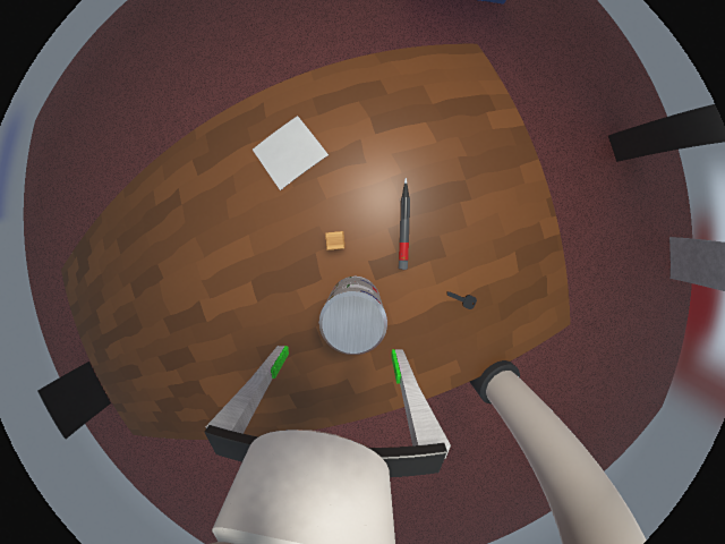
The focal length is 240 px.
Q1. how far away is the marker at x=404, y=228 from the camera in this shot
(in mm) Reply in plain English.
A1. 335 mm from the camera.

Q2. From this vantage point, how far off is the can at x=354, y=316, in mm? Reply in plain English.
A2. I'd say 252 mm.

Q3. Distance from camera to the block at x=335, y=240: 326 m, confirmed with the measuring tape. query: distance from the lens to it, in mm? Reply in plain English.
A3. I think there's been a mix-up: it looks like 326 mm, not 326 m.

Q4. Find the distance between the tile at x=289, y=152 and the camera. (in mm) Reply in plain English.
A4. About 328 mm from the camera.

